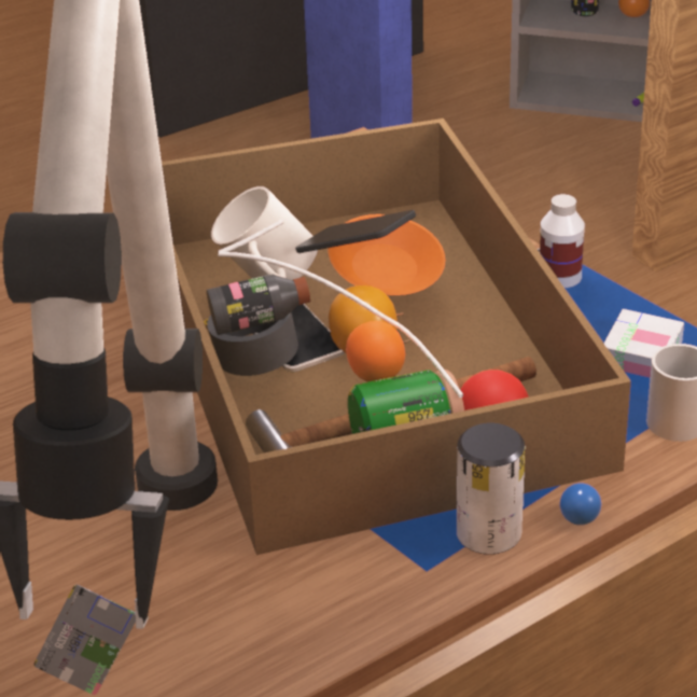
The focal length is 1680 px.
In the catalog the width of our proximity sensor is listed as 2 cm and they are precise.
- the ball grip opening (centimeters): 4
